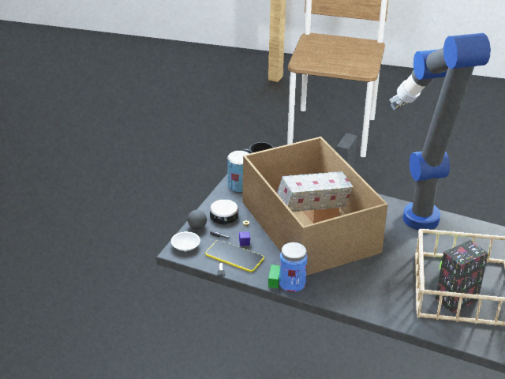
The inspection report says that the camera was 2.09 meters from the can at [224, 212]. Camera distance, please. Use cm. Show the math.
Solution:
Depth = 209.0 cm (your figure)
No estimate is needed, so the answer is 209.0 cm.
